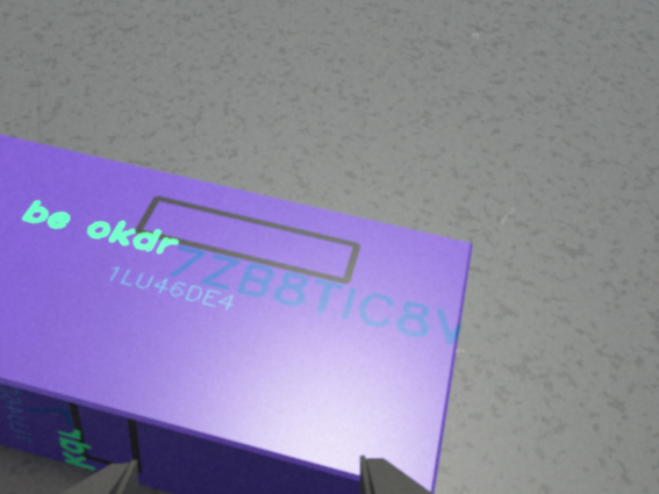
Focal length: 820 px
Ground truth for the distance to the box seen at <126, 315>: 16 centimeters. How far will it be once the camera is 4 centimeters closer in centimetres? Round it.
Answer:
12 centimeters
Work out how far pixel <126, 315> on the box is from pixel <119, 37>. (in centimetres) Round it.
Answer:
14 centimeters
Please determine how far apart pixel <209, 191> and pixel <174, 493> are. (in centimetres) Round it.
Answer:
7 centimeters
